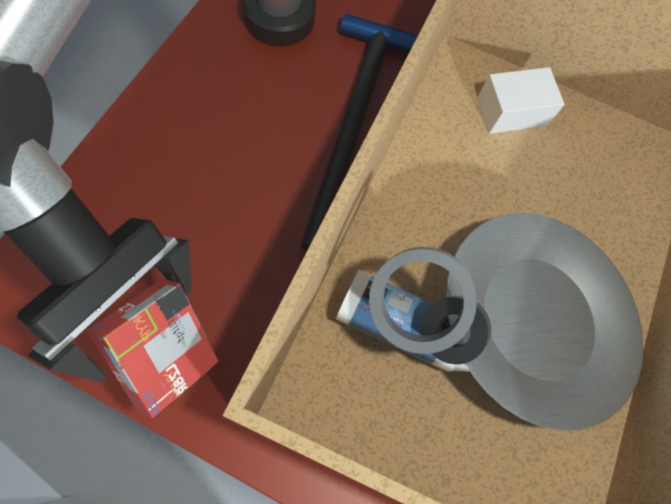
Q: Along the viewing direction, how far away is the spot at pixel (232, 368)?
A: I'd say 589 millimeters.
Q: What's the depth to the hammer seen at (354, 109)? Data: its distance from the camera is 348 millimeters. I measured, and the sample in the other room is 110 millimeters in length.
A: No need to estimate: it's 348 millimeters.
